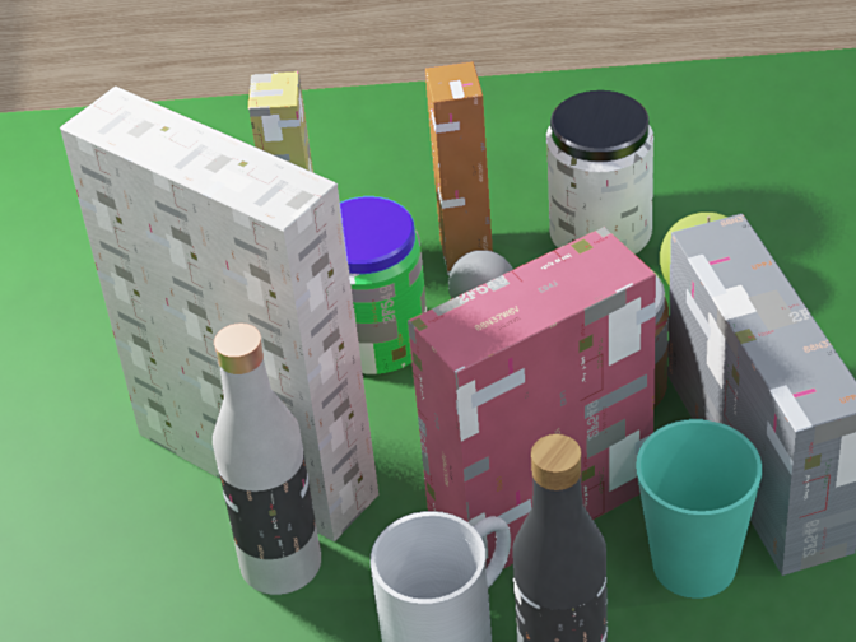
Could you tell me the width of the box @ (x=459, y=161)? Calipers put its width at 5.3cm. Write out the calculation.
Real span ≈ 5.3 cm (from the question)
There's nothing to calculate: the width is 5.3 cm.
